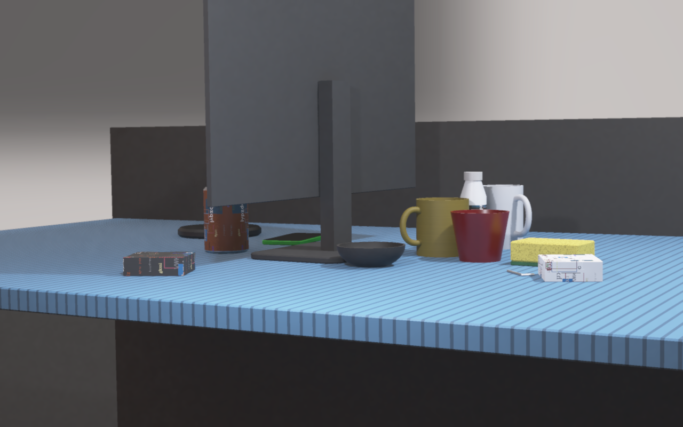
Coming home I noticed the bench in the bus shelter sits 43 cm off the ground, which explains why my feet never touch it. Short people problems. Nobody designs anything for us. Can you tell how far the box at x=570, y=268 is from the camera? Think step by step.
Physical size ≈ 8.3 cm
Edge pixels: (538, 268), (602, 268)
Size in the image = 602 − 538 = 64 px
Focal length ≈ 1110 px
Depth = focal length × physical size ÷ size in the image = 1110 × 8.3 ÷ 64 = 144.0 cm
